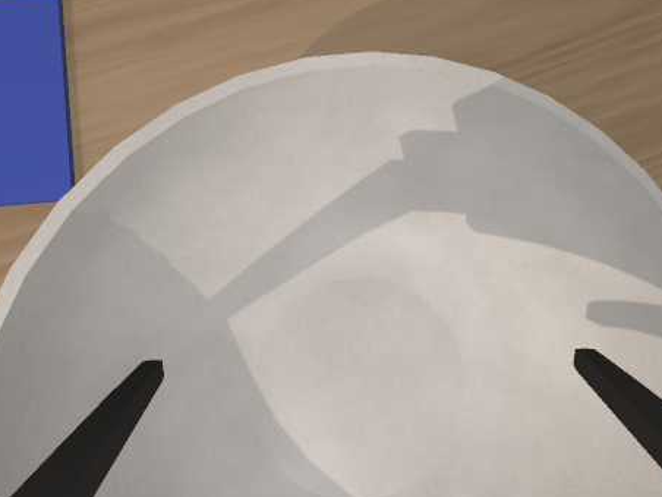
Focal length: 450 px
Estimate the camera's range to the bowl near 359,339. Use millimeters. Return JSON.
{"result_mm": 140}
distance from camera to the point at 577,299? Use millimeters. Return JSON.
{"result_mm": 131}
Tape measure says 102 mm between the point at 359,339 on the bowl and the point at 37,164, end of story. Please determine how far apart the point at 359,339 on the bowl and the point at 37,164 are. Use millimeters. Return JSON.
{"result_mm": 102}
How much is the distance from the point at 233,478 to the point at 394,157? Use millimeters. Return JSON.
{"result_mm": 96}
